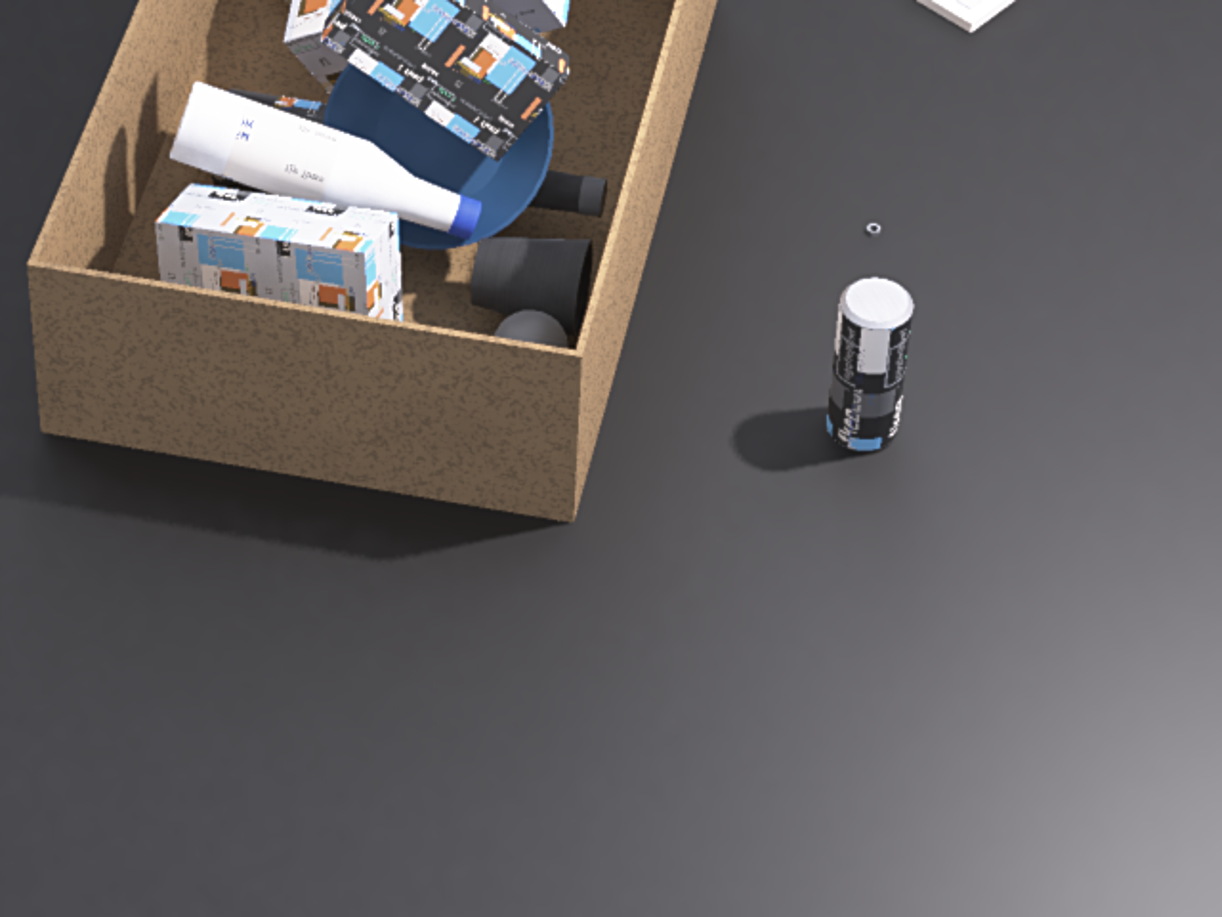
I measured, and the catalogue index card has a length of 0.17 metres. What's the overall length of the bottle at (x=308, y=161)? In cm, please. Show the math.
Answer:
Distance ≈ 309.9 cm
Edges: (181, 119), (477, 222)
Size in pixels = √((477 - 181)² + (222 - 119)²) = 313 px
Focal length ≈ 4180 px
Physical size = distance × size in pixels / focal length = 309.9 × 313 / 4180 = 23.2 cm
